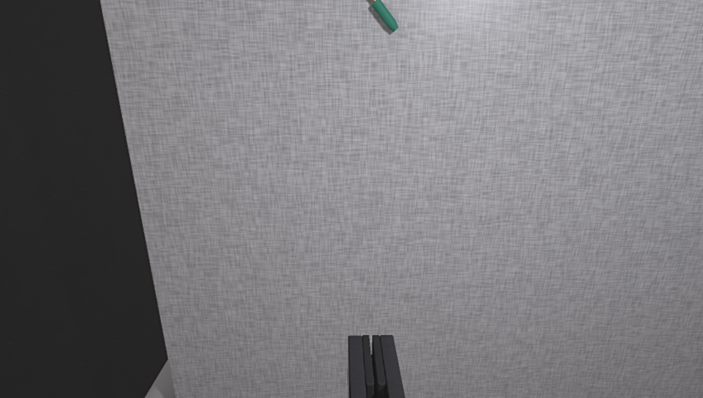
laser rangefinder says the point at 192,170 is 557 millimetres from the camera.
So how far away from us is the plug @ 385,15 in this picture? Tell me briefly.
488 millimetres from the camera.

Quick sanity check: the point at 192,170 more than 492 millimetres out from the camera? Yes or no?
Yes

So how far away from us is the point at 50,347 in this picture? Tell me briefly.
Depth: 2080 millimetres.

